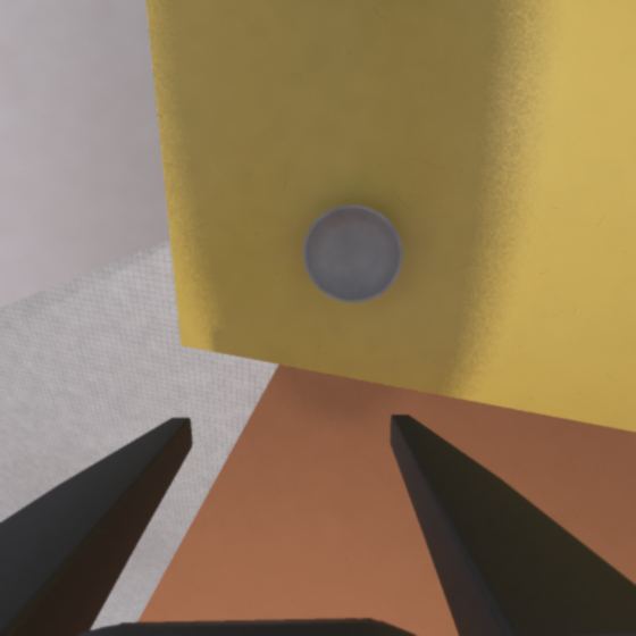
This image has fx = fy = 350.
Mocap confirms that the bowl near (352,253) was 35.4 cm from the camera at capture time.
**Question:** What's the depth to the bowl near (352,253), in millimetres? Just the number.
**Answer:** 354

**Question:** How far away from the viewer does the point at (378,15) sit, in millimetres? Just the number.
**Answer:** 274

